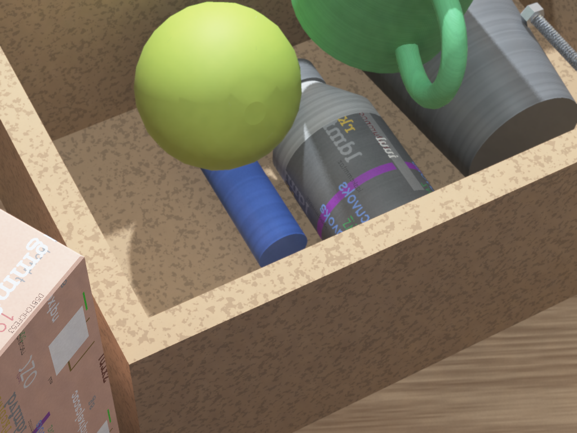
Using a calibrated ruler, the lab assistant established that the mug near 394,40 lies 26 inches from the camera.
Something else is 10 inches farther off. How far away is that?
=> That comes to 36 inches.
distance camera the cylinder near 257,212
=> The depth is 28.3 inches.
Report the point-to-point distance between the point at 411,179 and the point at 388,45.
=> It comes to 2.9 inches.
